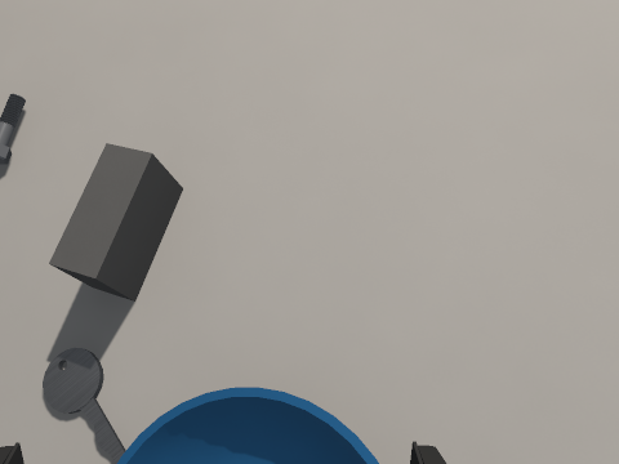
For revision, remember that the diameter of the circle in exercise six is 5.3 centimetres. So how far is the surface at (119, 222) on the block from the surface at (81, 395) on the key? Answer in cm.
6.9
